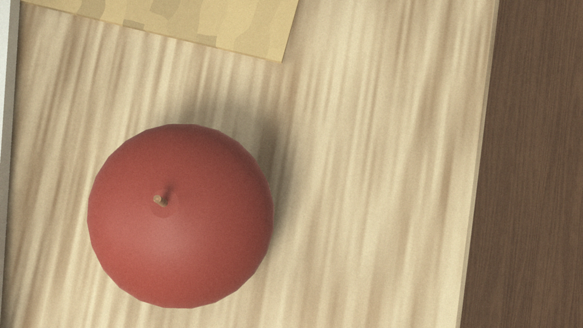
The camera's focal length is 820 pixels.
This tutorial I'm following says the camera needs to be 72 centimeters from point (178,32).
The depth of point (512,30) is 131.3 centimeters.
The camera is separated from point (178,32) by 34.3 centimeters.
